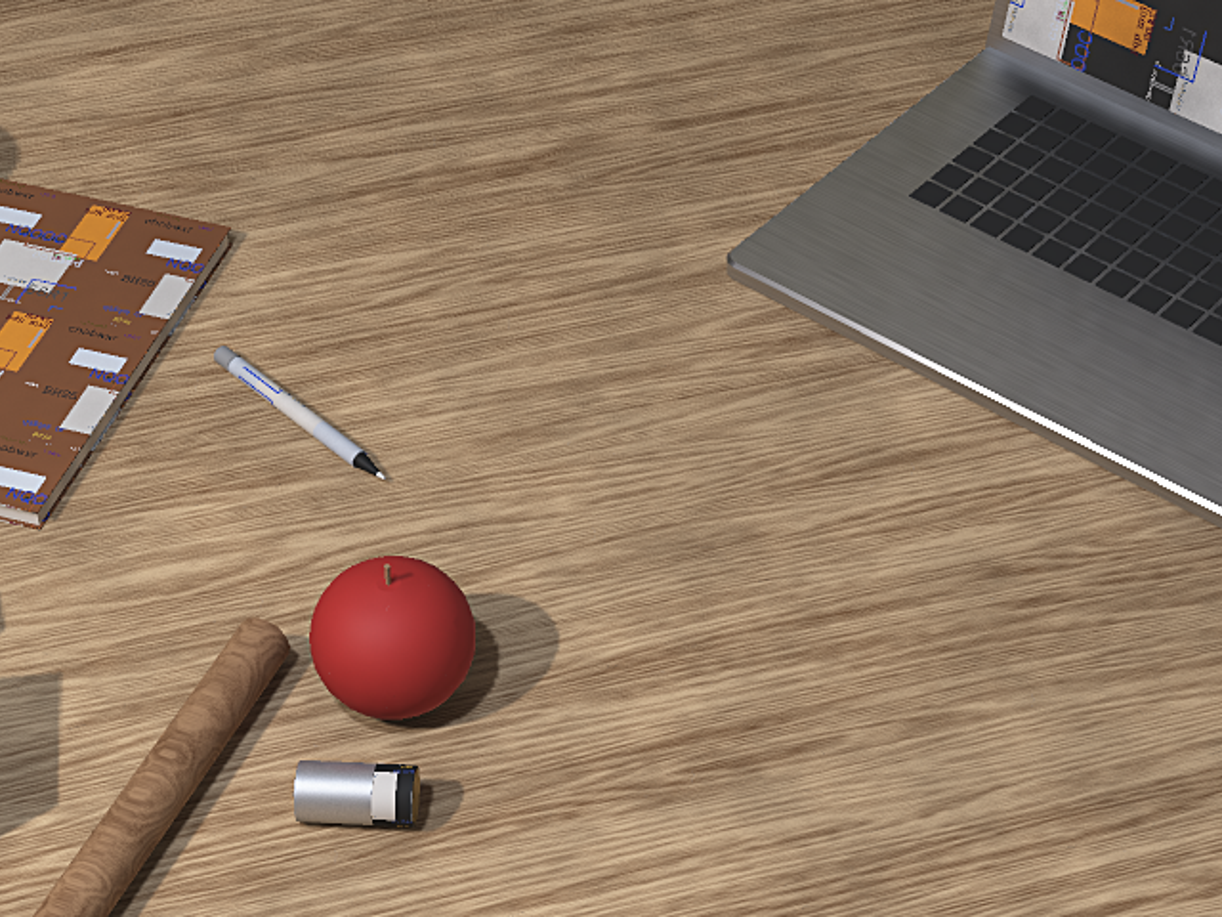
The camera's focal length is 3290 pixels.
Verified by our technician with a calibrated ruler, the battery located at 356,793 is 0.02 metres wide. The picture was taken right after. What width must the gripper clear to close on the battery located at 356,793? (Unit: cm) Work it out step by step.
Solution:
Physical size ≈ 2.0 cm, as given
Answer: 2.0 cm
